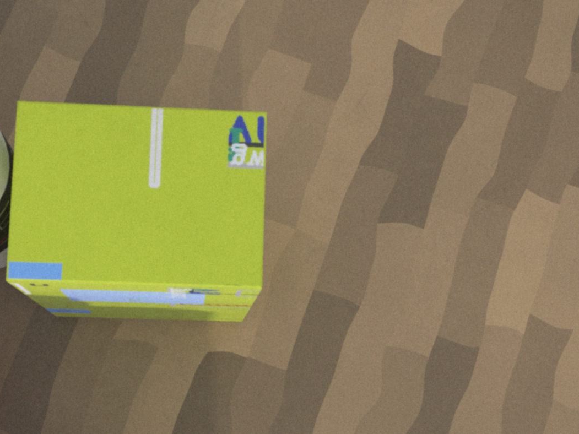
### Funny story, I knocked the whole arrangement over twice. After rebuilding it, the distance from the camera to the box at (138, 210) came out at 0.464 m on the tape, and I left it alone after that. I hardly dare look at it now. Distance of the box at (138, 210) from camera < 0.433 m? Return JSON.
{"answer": false}

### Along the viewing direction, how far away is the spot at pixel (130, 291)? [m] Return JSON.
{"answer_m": 0.485}

